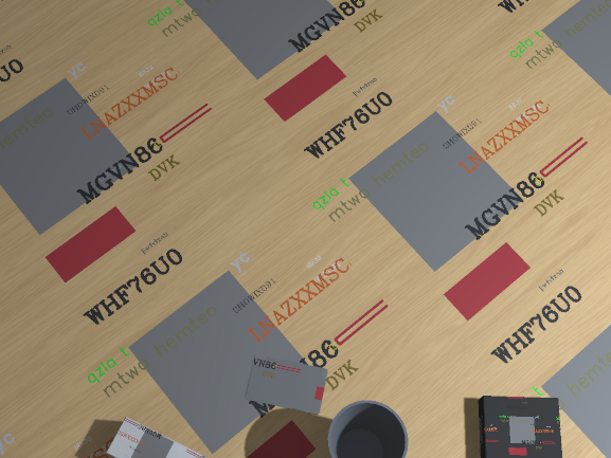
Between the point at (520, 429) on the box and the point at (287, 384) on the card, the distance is 26.4 cm.
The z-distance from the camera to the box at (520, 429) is 99.9 cm.
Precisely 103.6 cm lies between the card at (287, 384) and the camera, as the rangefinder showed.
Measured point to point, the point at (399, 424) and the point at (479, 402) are 14.3 cm apart.
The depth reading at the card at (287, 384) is 103.6 cm.
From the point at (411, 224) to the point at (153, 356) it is 34.9 cm.
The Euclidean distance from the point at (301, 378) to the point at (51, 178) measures 39.7 cm.
